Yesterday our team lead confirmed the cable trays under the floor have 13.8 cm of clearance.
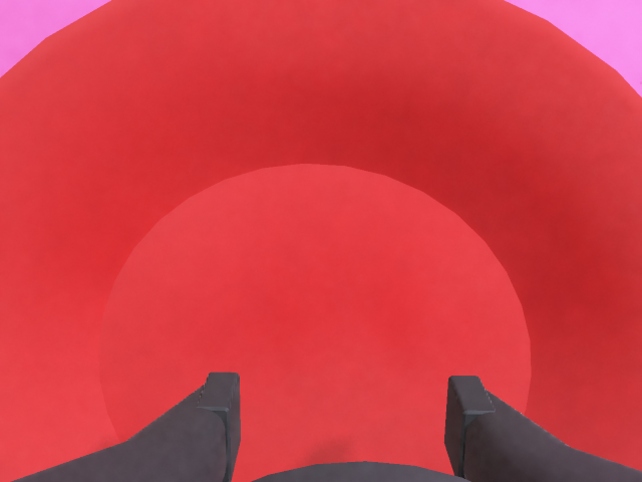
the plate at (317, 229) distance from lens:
14.6 cm
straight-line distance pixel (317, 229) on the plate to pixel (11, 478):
9.3 cm
